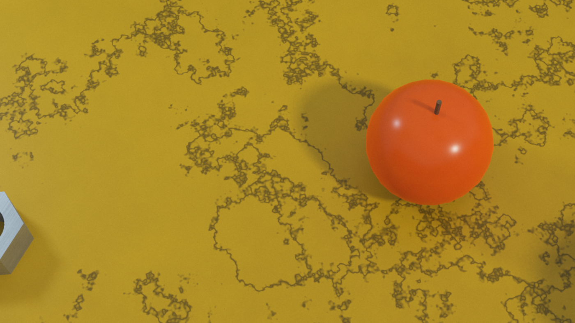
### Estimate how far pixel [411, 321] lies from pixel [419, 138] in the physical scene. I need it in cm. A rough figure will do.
9

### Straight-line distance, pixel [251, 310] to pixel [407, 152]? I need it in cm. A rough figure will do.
11

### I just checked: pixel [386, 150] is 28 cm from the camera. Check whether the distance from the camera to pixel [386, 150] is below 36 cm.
yes

